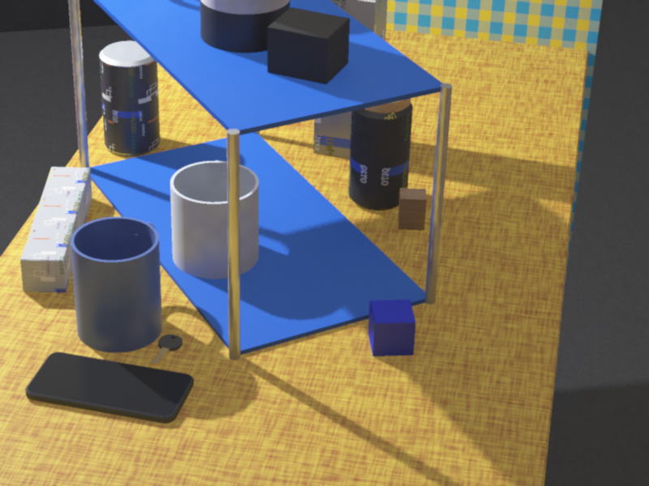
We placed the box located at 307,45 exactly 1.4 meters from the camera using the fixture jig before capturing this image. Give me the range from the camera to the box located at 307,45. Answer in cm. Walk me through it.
Distance from the camera: about 140.0 cm (as stated)
So the depth is 140.0 cm.
